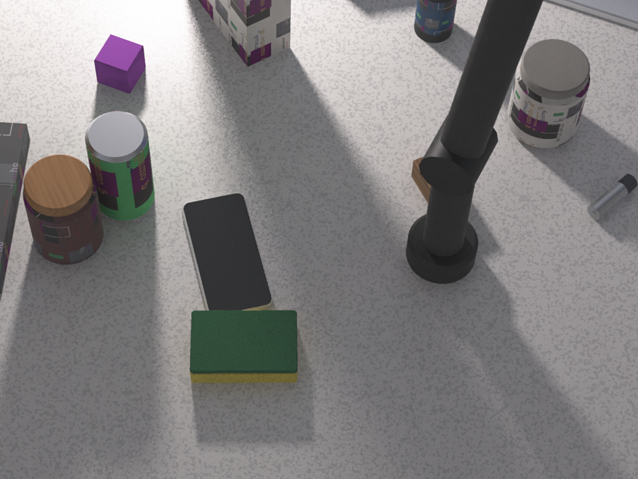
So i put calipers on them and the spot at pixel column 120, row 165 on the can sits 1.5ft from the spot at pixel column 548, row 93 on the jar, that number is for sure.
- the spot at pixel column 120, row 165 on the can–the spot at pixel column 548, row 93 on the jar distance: 1.5ft
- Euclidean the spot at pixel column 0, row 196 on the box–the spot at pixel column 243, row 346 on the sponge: 1ft
